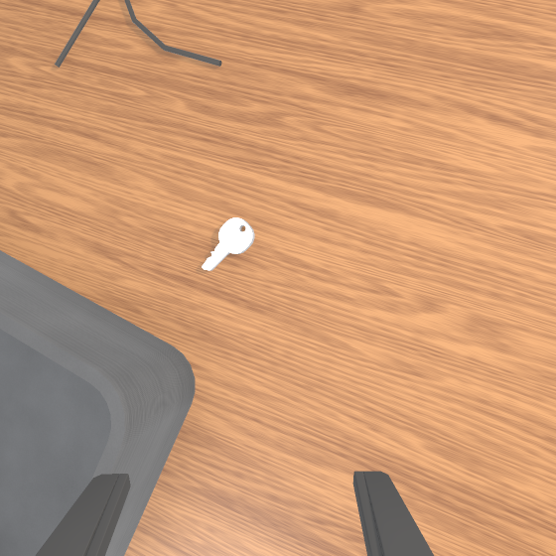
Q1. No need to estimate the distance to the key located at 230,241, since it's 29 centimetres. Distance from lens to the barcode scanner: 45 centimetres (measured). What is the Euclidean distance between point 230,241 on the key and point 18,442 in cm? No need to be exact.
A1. ~22 centimetres.

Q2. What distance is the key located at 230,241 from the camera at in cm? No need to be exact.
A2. 29 centimetres.

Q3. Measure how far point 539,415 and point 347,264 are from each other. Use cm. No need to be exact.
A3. ~14 centimetres.

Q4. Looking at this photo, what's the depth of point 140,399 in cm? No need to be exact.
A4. ~24 centimetres.

